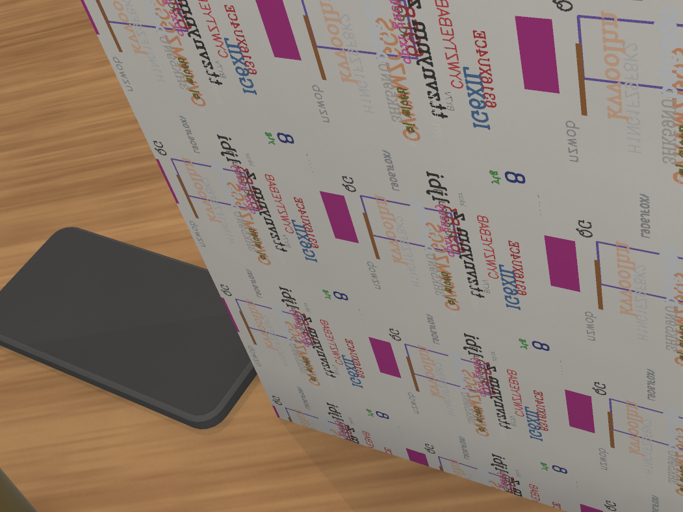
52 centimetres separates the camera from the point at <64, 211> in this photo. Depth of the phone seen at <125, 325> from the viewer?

44.4 centimetres

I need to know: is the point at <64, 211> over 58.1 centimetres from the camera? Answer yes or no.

no

